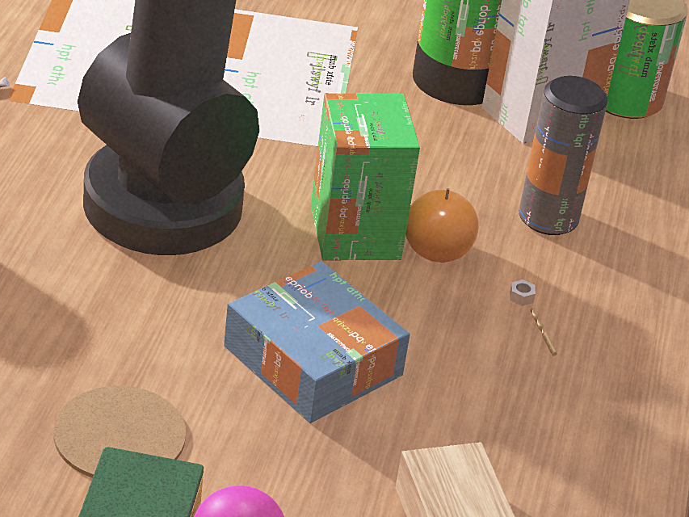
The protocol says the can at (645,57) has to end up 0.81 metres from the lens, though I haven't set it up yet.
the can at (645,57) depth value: 1.7 metres
